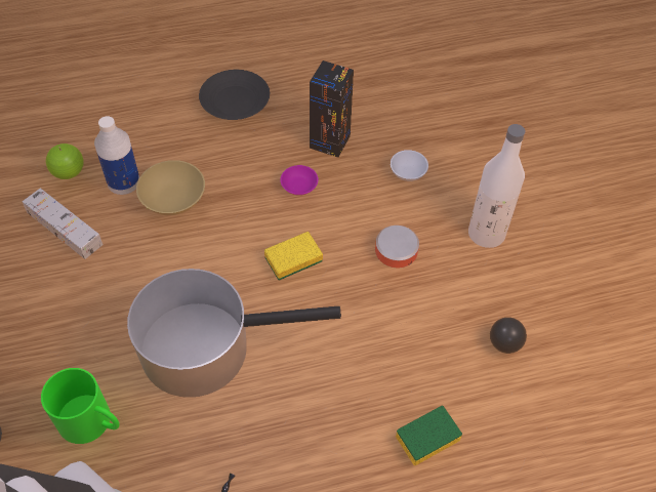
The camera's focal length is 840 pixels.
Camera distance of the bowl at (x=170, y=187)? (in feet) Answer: 5.7
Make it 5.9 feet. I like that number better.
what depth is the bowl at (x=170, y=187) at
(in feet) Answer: 5.7
